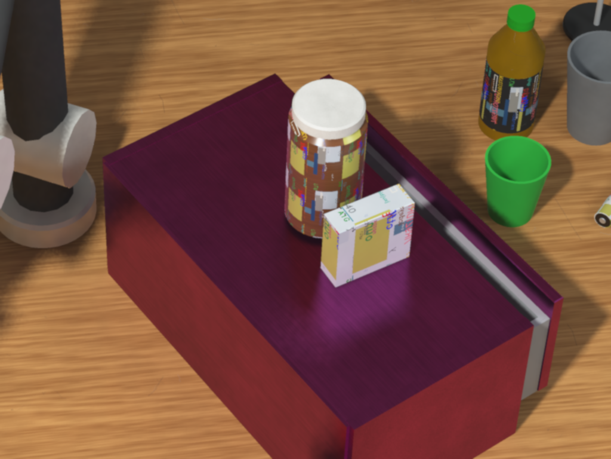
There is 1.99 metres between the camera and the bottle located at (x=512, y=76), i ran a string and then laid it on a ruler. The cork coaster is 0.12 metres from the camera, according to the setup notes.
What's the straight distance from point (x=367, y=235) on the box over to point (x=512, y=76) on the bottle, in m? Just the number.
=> 0.34
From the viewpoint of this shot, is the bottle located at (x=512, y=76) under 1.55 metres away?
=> no
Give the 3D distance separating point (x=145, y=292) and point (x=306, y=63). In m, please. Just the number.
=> 0.35
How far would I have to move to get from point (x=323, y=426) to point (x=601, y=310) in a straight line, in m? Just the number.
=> 0.34
